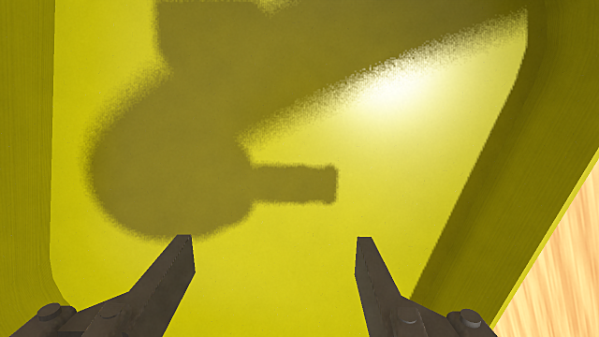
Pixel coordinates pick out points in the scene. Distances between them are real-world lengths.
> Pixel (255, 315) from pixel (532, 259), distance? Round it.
0.17 m
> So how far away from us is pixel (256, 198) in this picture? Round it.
0.19 m
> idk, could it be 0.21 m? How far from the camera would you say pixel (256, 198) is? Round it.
0.19 m
